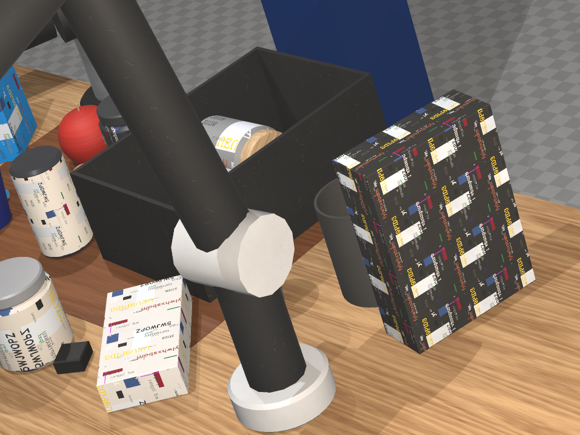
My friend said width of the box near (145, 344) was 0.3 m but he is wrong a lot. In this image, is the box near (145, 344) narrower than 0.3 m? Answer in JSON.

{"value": true}

